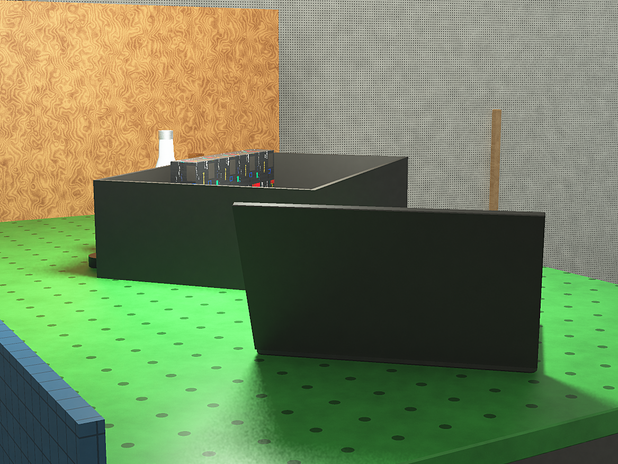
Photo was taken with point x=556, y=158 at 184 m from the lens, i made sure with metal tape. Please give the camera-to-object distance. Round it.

It looks closer to 184 inches, so I'd double-check that 184 m.

